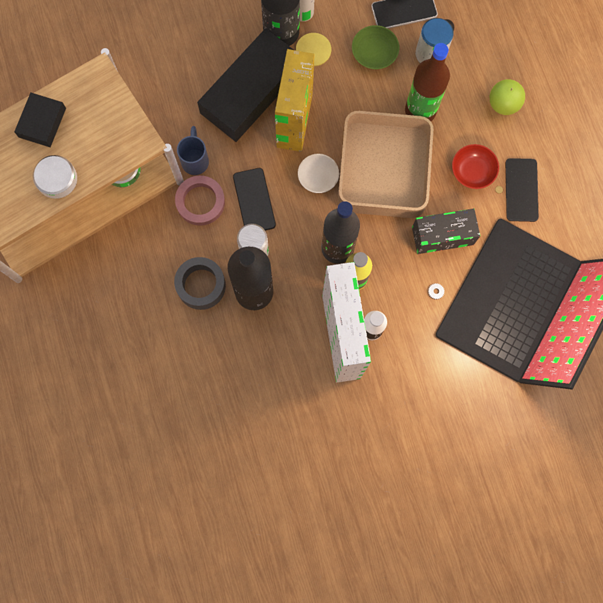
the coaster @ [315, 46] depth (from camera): 2.16 m
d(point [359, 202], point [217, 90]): 0.42 m
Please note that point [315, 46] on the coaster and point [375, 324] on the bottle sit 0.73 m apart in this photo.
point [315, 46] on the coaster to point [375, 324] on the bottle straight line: 0.73 m
